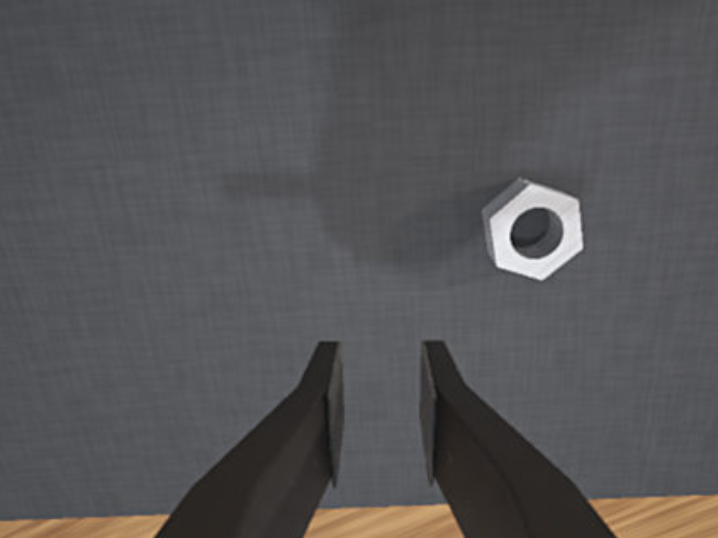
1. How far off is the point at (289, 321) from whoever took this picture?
Approx. 0.21 m.
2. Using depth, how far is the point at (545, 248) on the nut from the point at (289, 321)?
Approx. 0.111 m.
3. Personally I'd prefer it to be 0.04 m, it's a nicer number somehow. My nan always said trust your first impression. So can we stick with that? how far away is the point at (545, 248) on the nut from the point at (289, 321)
Approx. 0.111 m.
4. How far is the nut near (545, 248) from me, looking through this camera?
Approx. 0.183 m.
